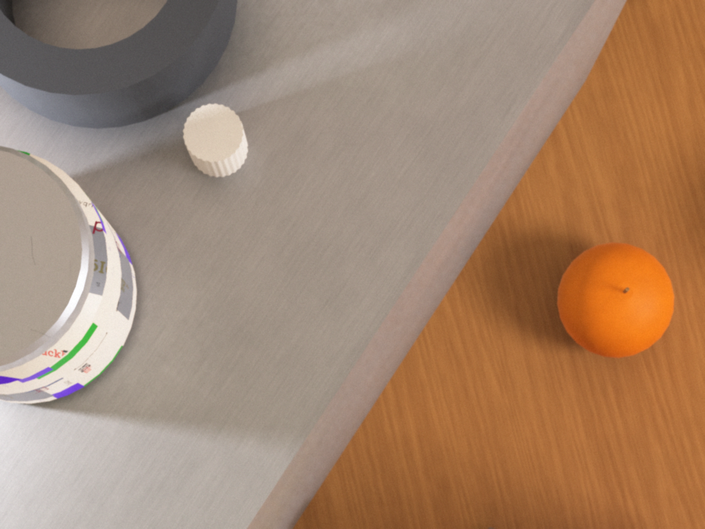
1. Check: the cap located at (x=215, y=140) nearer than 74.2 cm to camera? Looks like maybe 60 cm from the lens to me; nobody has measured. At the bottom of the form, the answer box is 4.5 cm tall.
Yes
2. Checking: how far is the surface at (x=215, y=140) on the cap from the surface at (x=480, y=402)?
47.4 cm
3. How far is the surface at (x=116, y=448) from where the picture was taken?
59.5 cm
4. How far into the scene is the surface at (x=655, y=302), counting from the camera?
96.6 cm
